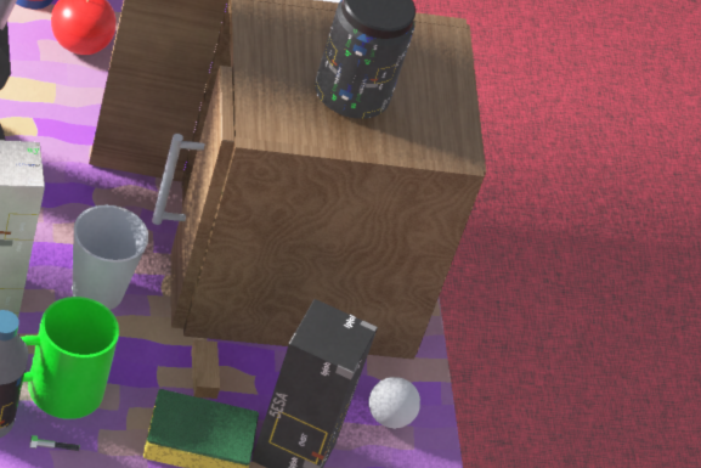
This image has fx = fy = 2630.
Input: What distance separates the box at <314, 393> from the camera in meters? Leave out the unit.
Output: 2.76
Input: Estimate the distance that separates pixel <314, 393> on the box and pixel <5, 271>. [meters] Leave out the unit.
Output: 0.37
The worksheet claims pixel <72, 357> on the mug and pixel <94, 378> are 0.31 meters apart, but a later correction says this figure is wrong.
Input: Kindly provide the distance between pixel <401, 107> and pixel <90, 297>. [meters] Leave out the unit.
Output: 0.42
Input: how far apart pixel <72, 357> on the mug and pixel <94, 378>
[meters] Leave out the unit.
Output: 0.05
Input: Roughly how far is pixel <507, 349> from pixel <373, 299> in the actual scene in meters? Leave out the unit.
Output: 1.11
